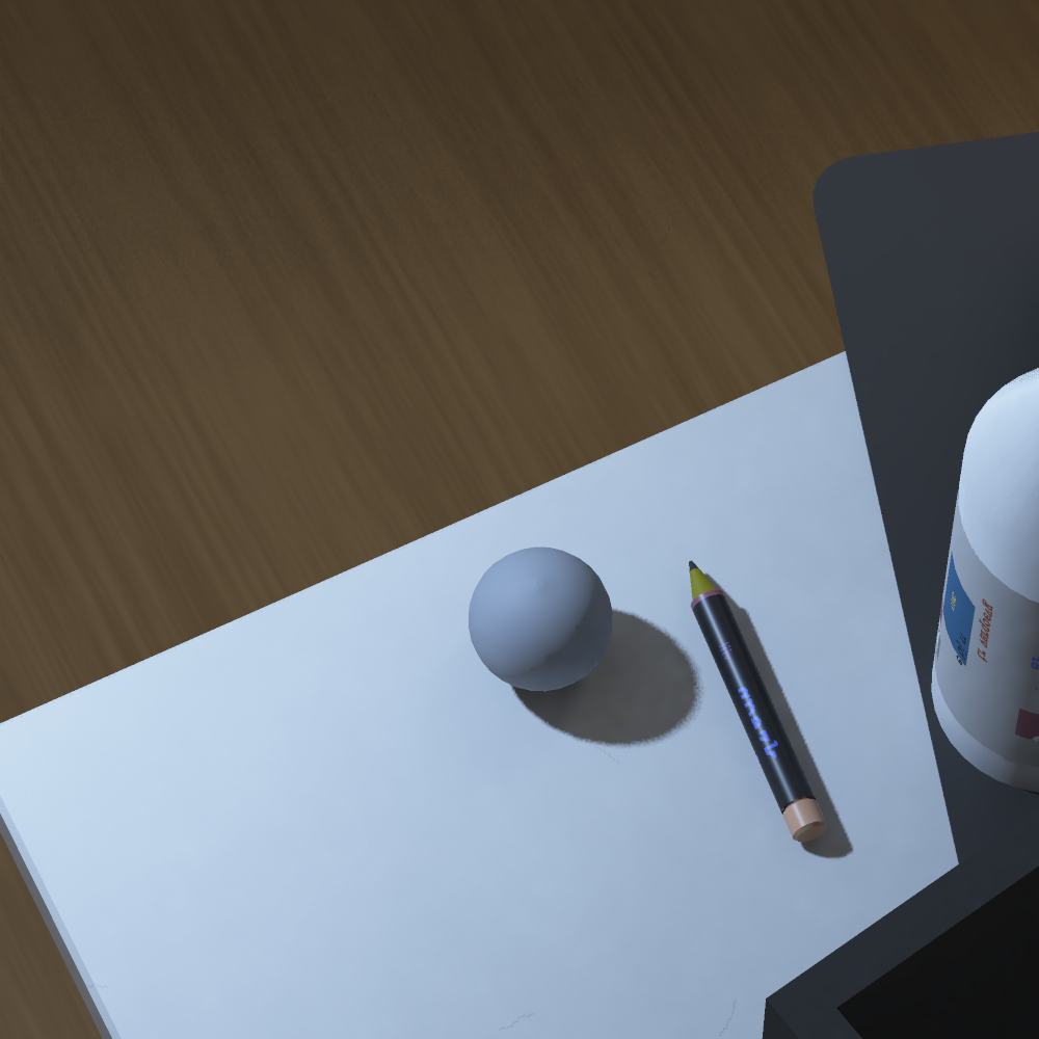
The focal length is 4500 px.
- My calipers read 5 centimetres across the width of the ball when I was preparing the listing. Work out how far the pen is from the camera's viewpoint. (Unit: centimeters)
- 159 centimetres.
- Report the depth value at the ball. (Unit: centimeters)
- The depth is 157 centimetres.
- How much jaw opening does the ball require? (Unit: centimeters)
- The answer is 5 centimetres.
